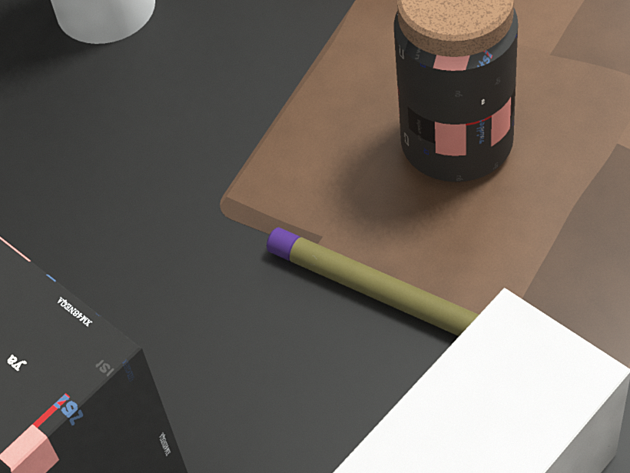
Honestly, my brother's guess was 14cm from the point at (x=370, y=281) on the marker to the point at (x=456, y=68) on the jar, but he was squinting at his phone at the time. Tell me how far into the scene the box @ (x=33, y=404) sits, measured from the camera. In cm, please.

approximately 51cm

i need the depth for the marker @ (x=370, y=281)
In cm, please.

approximately 71.7cm

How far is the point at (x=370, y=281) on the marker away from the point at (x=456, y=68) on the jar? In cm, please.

approximately 11.5cm

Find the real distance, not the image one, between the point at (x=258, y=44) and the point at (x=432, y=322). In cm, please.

approximately 22cm

